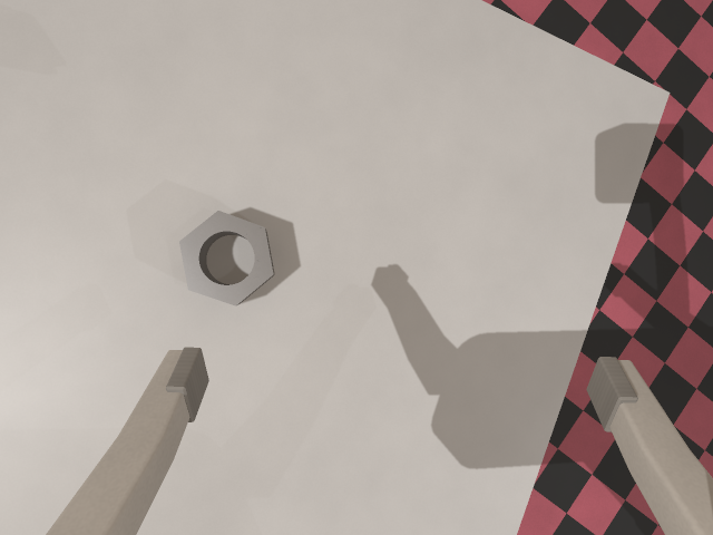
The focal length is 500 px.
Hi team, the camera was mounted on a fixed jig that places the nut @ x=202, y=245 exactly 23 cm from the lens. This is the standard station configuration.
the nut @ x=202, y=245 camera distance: 23 cm
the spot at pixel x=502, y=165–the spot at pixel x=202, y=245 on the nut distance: 16 cm
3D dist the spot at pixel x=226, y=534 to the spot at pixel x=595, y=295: 23 cm
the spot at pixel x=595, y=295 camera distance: 28 cm
